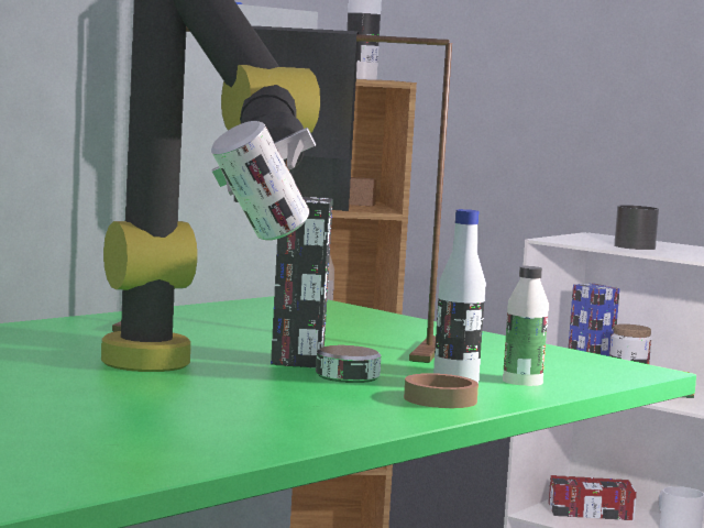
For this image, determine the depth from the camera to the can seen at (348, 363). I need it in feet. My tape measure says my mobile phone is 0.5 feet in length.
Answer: Roughly 6.4 feet
